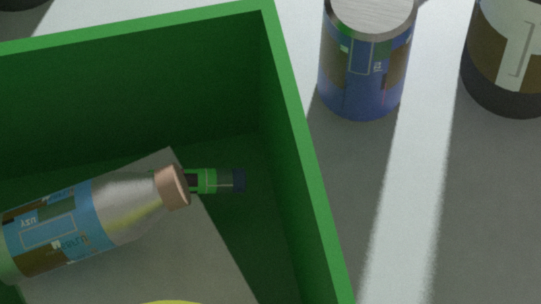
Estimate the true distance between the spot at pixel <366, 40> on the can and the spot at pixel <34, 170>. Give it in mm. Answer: 265 mm
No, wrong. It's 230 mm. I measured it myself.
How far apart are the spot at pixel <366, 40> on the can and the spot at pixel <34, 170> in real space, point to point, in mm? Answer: 230 mm
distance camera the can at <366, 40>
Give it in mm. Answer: 891 mm
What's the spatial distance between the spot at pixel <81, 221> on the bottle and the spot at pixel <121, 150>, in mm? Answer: 125 mm
